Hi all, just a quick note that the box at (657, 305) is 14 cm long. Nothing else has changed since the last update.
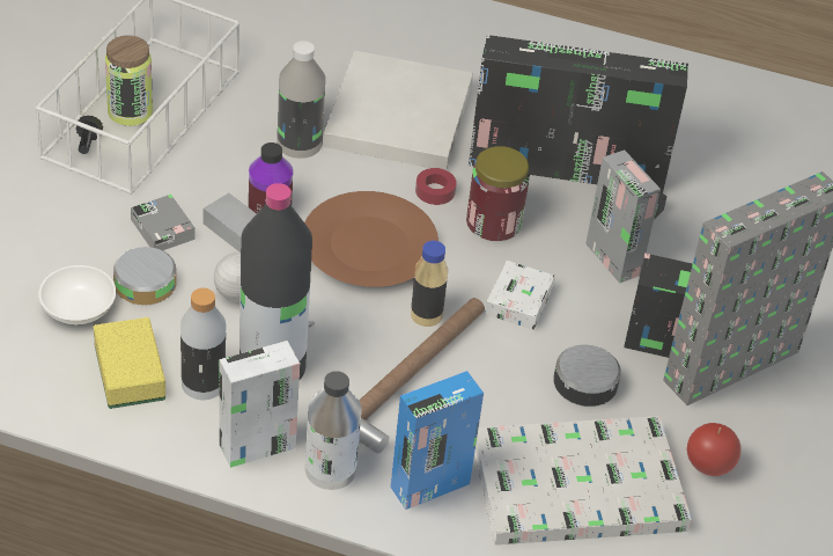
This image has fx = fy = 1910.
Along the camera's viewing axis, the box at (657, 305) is 258 cm out.
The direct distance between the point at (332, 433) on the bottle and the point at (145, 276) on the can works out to 43 cm.
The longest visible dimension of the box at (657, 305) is 14 cm.
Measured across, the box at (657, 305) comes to 6 cm.
